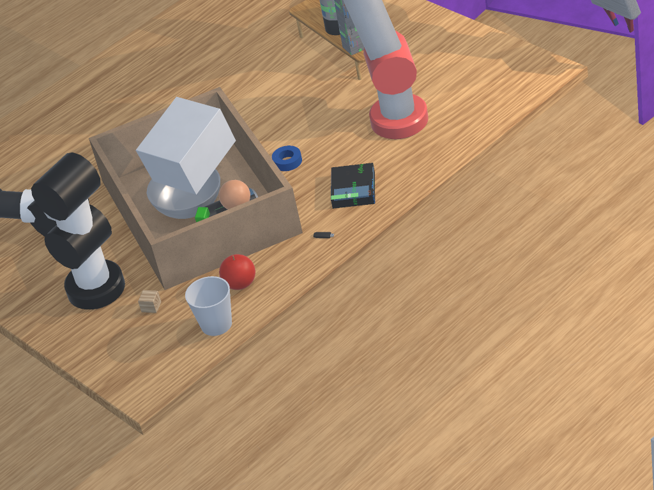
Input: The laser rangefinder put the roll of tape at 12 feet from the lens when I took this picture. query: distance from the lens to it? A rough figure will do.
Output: 12 feet
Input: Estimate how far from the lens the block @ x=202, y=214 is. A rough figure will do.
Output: 11 feet
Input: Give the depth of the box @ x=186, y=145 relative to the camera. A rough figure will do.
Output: 11 feet
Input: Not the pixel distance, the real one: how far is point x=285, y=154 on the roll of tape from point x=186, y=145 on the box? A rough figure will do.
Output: 1 foot
